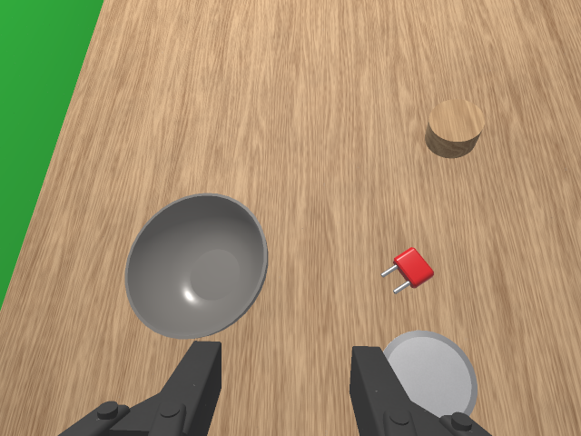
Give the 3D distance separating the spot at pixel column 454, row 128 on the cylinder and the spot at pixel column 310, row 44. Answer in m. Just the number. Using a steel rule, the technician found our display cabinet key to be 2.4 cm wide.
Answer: 0.238
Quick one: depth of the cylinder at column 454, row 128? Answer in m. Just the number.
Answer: 0.374
